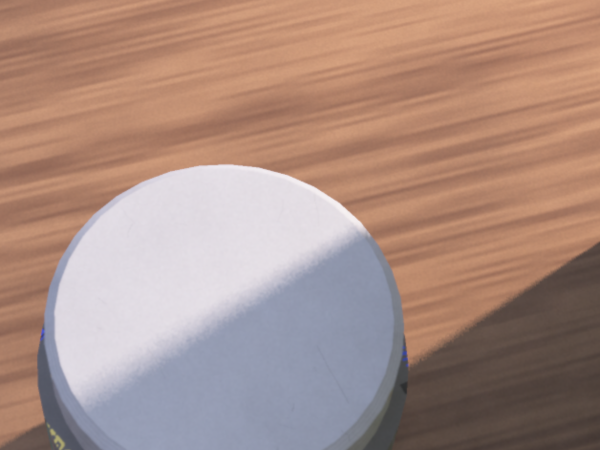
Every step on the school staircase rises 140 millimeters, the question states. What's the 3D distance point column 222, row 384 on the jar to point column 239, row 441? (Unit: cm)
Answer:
Roughly 1.1 cm.
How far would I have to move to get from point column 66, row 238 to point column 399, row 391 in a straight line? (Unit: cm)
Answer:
About 12.5 cm.
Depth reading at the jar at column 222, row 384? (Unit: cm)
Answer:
The jar at column 222, row 384 sits about 28.5 cm away.
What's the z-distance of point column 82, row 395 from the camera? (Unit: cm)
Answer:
Looks like 28.2 cm.
